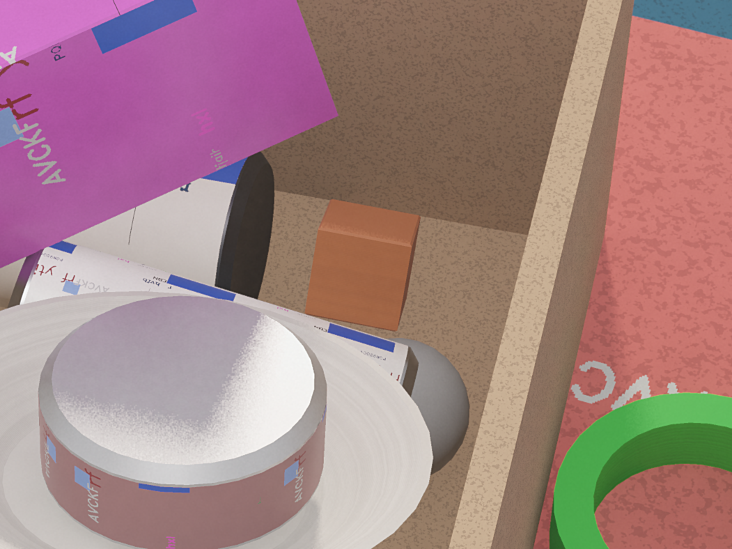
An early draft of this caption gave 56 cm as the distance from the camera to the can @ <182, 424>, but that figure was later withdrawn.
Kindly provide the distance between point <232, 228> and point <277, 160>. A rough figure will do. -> 10 cm
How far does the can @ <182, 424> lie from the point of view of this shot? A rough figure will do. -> 73 cm
